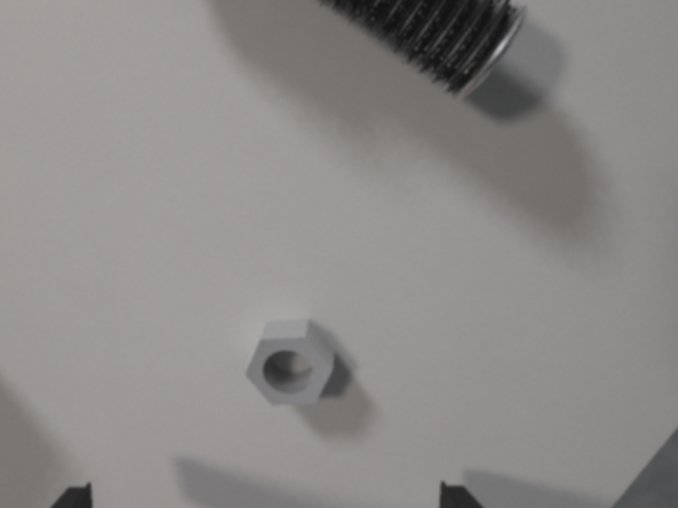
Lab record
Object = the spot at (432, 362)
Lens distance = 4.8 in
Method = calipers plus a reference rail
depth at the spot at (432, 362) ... 4.8 in
